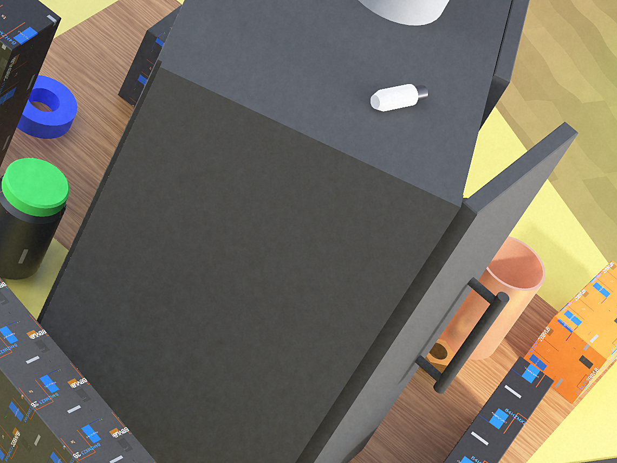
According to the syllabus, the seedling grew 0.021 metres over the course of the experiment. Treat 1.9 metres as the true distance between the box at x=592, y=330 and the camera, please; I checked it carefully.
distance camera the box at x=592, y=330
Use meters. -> 1.9 metres
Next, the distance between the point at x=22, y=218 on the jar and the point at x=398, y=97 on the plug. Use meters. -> 0.4 metres
